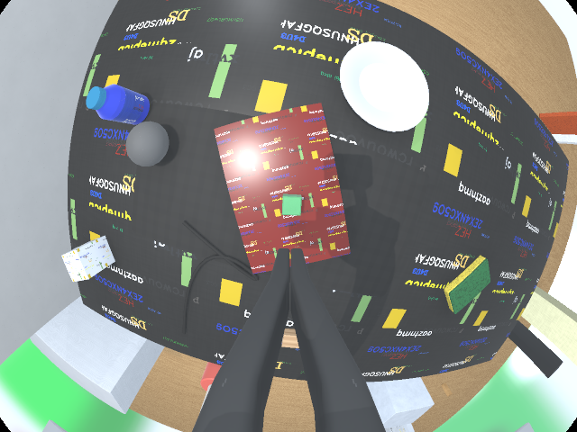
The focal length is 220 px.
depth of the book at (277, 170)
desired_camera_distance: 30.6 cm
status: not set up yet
26.9 cm.
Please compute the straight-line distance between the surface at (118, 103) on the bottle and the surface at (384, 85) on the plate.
37.1 cm.
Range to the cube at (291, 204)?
25.6 cm.
